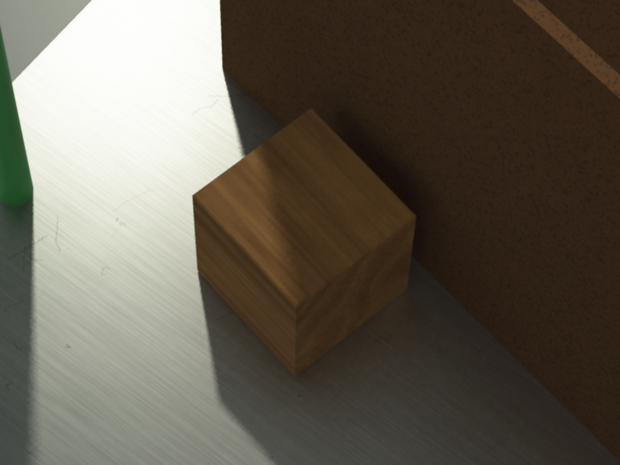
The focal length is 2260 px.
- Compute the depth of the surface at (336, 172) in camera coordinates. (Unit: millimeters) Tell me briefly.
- Around 645 mm.
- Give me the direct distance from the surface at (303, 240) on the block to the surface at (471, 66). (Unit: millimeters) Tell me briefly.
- 89 mm or so.
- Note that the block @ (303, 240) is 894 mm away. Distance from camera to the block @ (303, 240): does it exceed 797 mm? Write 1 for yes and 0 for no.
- 1
